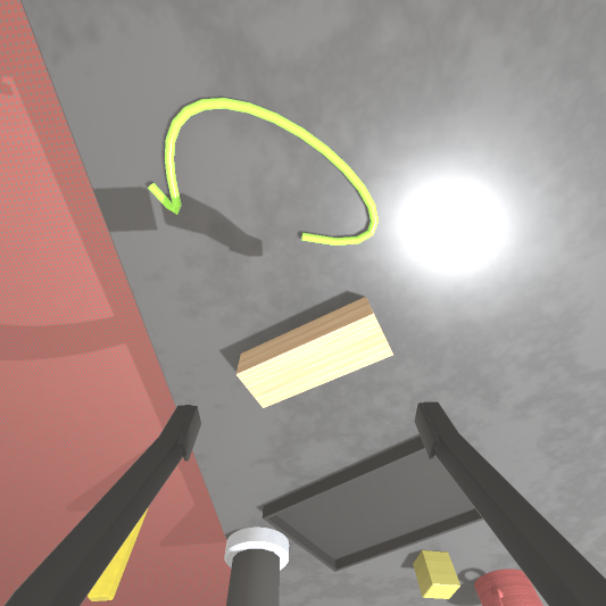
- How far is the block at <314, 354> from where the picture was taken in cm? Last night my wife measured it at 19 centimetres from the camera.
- 19cm.
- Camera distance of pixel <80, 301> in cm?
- 93.2cm.
